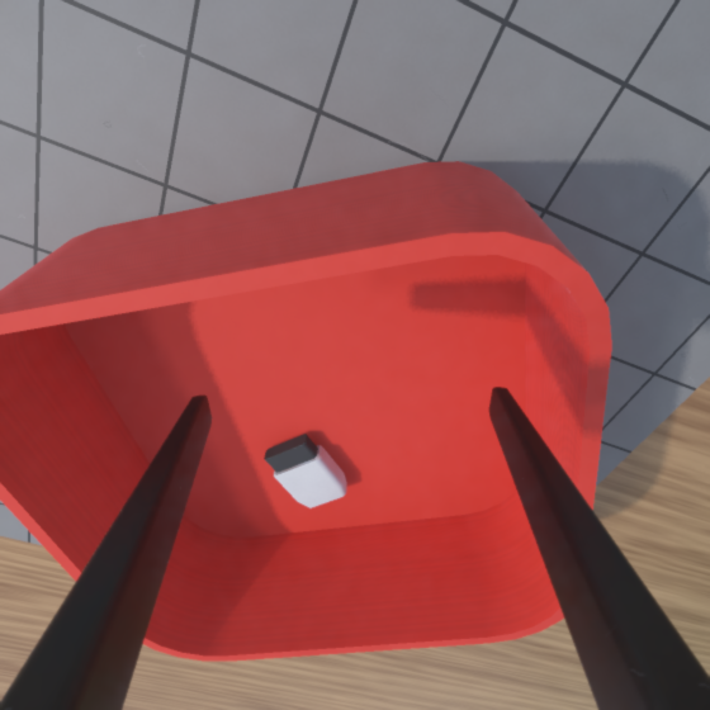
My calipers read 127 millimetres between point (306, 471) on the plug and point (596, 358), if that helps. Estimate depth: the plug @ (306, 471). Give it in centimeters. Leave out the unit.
20.1
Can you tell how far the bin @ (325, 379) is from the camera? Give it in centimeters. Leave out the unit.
18.6
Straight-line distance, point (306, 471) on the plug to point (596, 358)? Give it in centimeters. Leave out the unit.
12.7
